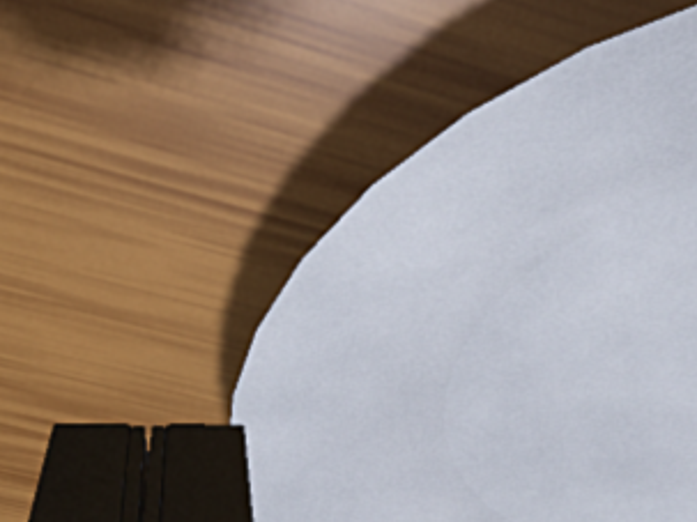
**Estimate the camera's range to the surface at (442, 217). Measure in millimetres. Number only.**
169

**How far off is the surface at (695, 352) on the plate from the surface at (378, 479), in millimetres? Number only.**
76

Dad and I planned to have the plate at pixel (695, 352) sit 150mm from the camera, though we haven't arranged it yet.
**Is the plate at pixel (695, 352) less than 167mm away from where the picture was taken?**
no

